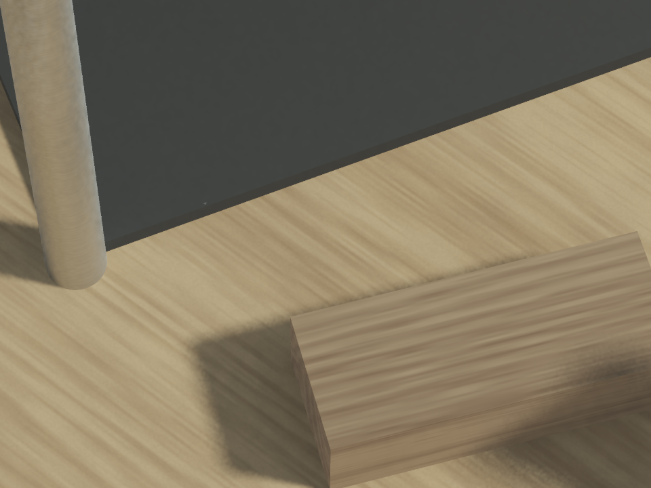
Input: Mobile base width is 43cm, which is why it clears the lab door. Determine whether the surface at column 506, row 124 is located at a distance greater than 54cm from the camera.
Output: Yep.
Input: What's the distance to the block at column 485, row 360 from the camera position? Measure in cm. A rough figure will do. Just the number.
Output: 80
